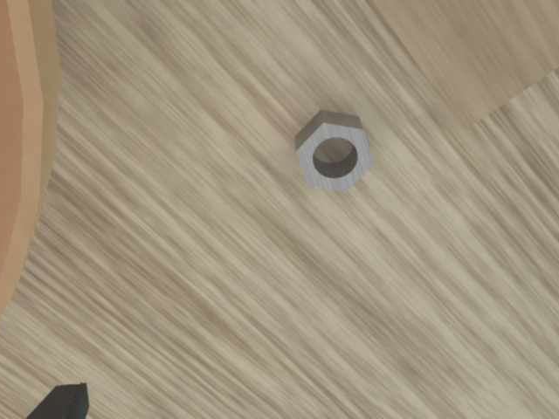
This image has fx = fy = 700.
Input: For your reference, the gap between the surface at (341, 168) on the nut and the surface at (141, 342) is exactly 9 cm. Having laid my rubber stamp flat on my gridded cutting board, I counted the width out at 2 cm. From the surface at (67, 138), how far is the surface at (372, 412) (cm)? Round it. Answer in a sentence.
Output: Measured point to point, the surface at (67, 138) and the surface at (372, 412) are 14 cm apart.
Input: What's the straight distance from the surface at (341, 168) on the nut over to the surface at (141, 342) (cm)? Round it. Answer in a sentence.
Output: Between the surface at (341, 168) on the nut and the surface at (141, 342), the distance is 9 cm.
